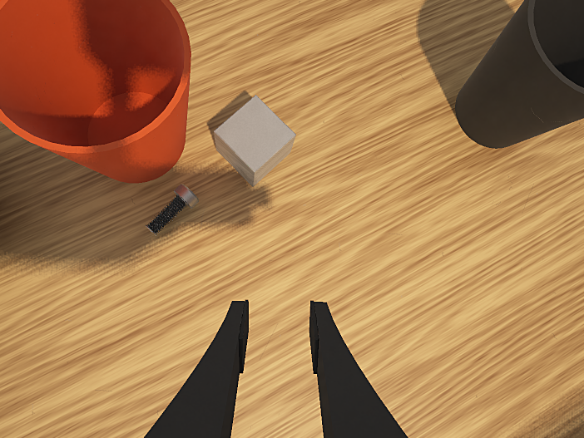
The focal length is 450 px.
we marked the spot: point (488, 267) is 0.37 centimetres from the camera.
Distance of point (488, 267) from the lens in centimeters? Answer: It looks closer to 30.1 centimetres, so I'd double-check that 0.37 centimetres.
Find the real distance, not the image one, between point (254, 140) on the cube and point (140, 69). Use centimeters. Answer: 8.1 centimetres
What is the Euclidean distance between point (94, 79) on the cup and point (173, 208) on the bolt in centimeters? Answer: 8.9 centimetres
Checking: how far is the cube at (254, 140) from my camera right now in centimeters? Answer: 26.3 centimetres
